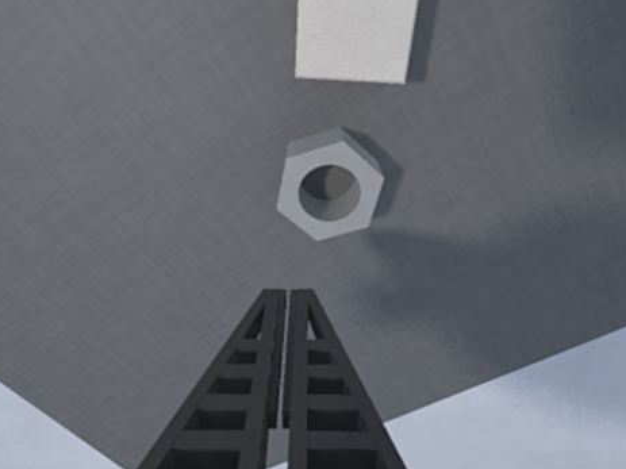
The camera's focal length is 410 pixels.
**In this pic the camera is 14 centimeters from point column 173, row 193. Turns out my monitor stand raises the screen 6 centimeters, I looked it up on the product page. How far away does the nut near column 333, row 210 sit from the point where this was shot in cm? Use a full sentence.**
The depth of the nut near column 333, row 210 is 13.5 centimeters.

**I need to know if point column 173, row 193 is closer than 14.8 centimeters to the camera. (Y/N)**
Y

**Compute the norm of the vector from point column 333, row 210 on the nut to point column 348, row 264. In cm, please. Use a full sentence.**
The distance from point column 333, row 210 on the nut to point column 348, row 264 is 2.9 centimeters.

